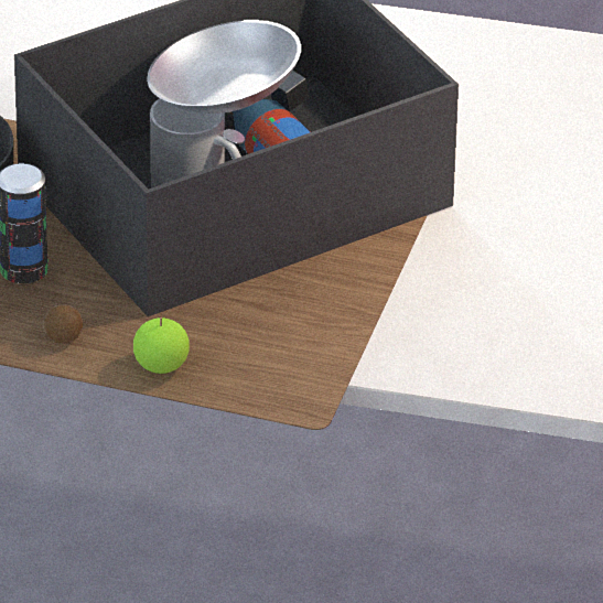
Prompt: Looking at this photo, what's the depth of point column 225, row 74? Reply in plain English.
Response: I'd estimate 4.75 meters.

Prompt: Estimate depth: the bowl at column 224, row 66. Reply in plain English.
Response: It's roughly 4.76 meters from the lens.

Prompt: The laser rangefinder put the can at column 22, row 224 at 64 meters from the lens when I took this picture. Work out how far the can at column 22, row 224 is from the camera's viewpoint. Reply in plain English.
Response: It looks closer to 4.57 meters, so I'd double-check that 64 meters.

